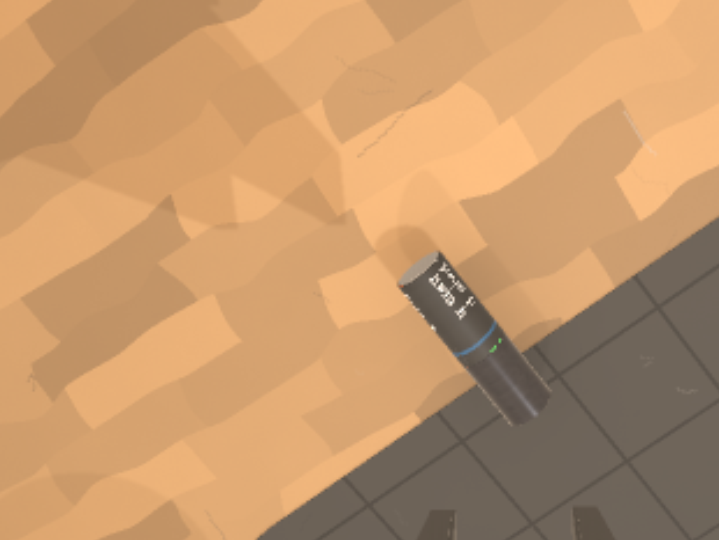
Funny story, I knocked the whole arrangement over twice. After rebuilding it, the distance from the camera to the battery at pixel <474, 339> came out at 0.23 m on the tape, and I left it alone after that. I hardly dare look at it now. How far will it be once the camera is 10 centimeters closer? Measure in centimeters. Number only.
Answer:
13
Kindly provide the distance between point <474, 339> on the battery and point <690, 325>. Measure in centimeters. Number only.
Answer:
6.1
